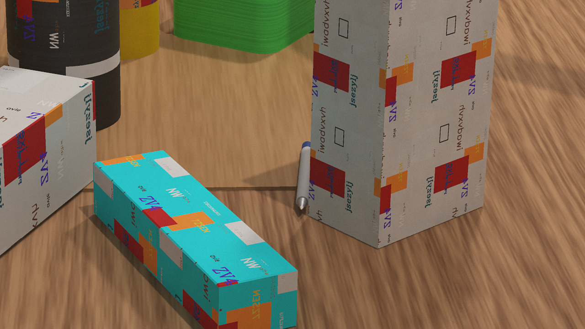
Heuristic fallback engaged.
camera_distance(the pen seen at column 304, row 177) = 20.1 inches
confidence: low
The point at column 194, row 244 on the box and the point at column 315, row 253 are 3.9 inches apart.
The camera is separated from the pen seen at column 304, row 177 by 43.4 inches.
